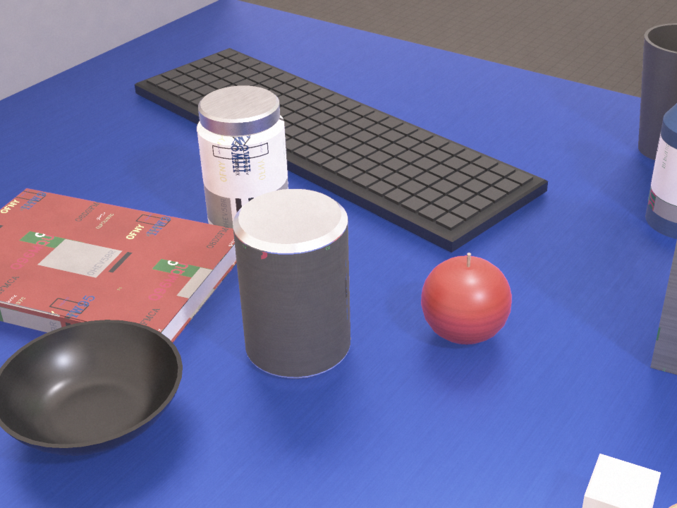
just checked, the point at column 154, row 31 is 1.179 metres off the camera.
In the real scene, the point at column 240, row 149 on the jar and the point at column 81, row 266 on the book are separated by 0.15 metres, point to point.
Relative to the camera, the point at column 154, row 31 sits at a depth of 1.179 metres.
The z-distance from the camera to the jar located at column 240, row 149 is 0.743 metres.
